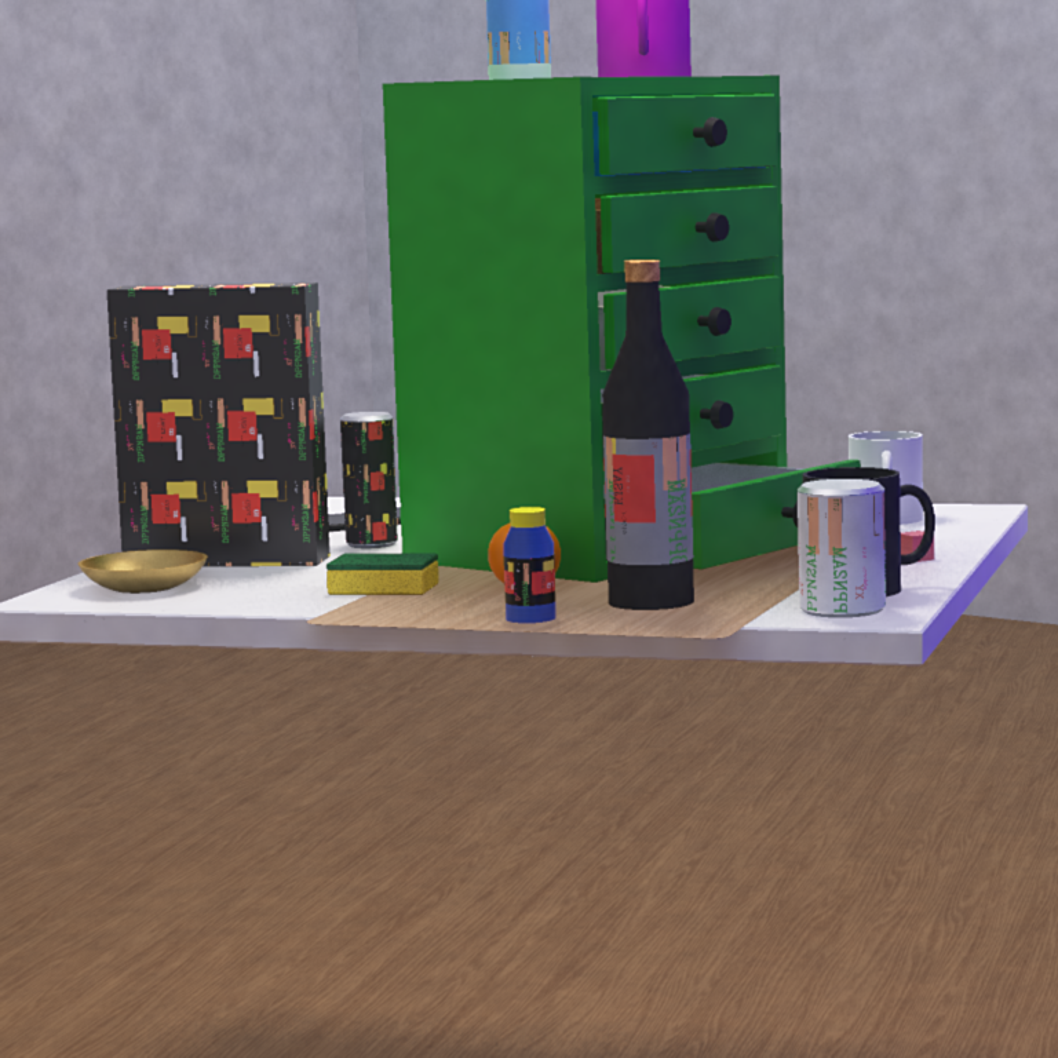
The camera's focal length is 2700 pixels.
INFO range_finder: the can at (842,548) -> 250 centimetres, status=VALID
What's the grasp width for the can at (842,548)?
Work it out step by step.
Depth ≈ 250.0 cm (your figure)
Opposite edges: (799, 549), (884, 547)
Apparent size = √((884 - 799)² + (549 - 547)²) = 85 px
Physical size = depth × apparent size / focal length = 250.0 × 85 / 2700 = 7.9 cm
